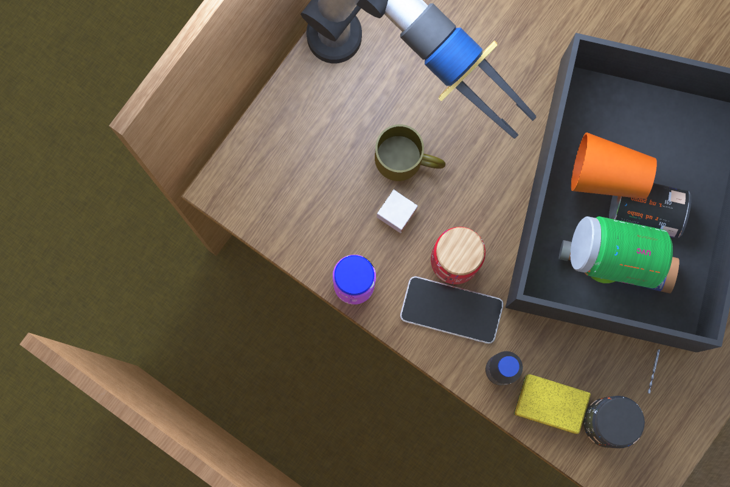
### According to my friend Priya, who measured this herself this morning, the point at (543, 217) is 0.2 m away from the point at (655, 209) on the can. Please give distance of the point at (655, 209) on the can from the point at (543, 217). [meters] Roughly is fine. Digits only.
0.2

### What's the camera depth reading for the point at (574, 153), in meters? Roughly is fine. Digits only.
2.9

